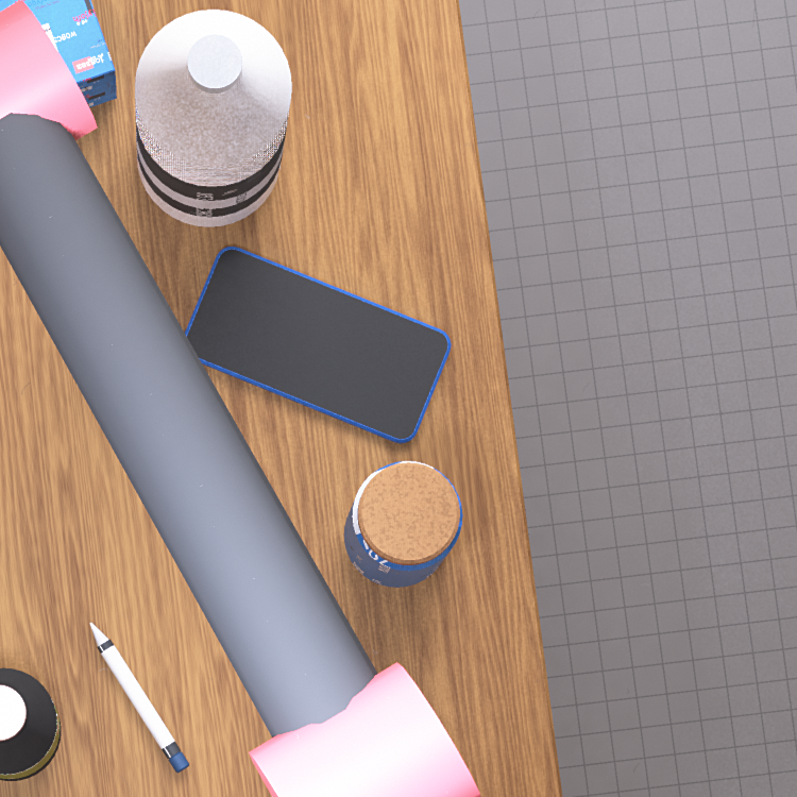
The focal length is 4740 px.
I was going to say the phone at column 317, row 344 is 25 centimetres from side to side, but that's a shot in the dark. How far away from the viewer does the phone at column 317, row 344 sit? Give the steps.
Real span ~ 7.4 cm
Endpoints: (293, 401), (339, 289)
Span in the image = sqrt((339 - 293)**2 + (401 - 289)**2) = 121 px
Depth = focal length * real span / span in the image = 4740 * 7.4 / 121 = 289.9 cm
